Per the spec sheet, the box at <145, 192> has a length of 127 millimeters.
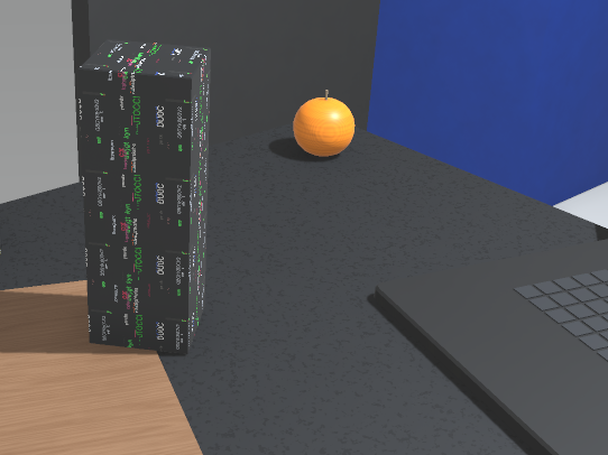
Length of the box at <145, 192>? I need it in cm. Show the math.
True size = 12.7 cm, as given
Answer: 12.7 cm
